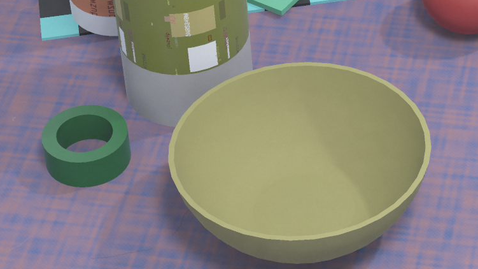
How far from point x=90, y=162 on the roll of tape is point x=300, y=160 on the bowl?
Approximately 0.117 m.

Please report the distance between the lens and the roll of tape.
Maybe 1.092 m.

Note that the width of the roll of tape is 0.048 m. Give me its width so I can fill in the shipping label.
Based on your figure, 0.048 m.

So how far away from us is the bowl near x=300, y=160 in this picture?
1.116 m.

